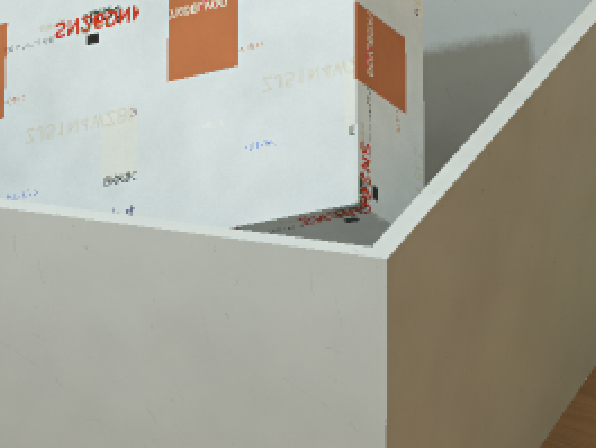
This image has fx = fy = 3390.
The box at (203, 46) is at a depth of 1.39 m.
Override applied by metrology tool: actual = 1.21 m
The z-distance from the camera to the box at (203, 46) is 1.21 m.
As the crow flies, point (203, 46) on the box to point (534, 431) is 0.19 m.
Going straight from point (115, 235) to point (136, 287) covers 0.02 m.
